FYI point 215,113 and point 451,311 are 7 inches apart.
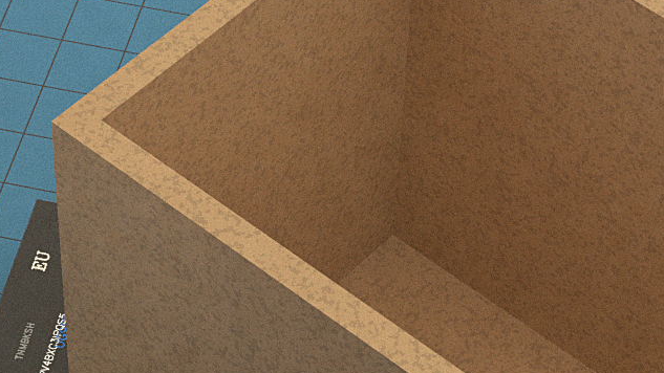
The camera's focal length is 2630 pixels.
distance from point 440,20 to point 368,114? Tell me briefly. Straight-line distance, point 440,20 to point 368,114: 2 inches.
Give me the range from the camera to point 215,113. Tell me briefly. In camera coordinates, point 215,113 has a depth of 33 inches.
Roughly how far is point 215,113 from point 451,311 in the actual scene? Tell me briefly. The distance from point 215,113 to point 451,311 is 7 inches.
